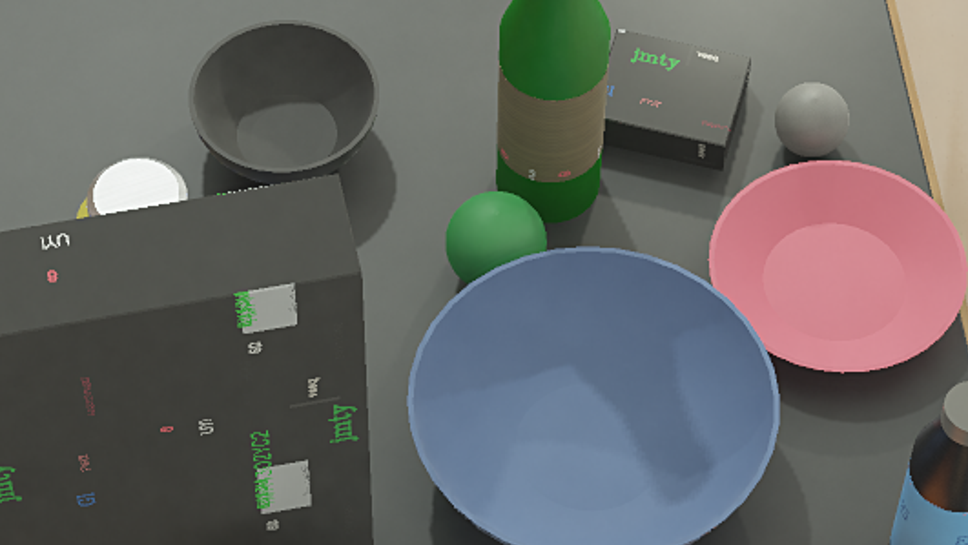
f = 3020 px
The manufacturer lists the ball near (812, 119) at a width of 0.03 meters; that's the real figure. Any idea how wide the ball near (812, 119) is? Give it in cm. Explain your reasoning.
Real span ≈ 3.0 cm (your figure)
Answer: 3.0 cm
